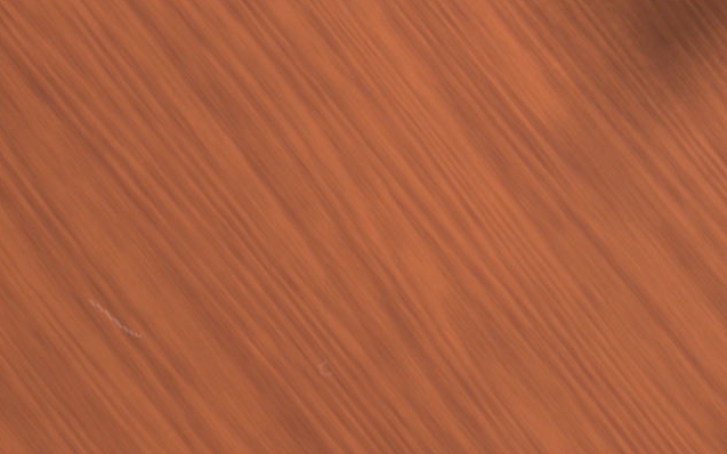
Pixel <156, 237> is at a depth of 26.4 inches.
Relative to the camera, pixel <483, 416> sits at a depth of 26.2 inches.
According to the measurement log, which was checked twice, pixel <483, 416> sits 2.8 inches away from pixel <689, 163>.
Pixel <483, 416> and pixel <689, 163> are 2.8 inches apart.
